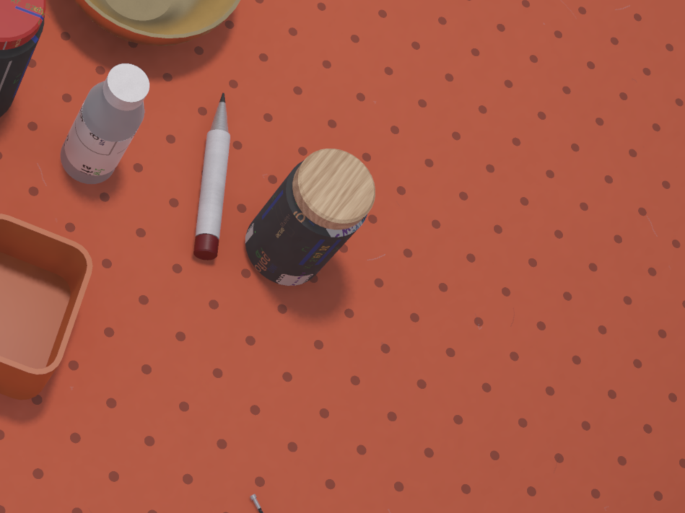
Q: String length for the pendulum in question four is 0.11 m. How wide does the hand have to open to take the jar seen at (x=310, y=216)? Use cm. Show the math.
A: Distance: about 123.3 cm
Opposite edges: (278, 187), (341, 245)
Size in the image = sqrt((341 - 278)^2 + (245 - 187)^2) = 86 px
Focal length: about 1730 px
Real size = distance * size in the image / focal length = 123.3 * 86 / 1730 = 6.1 cm
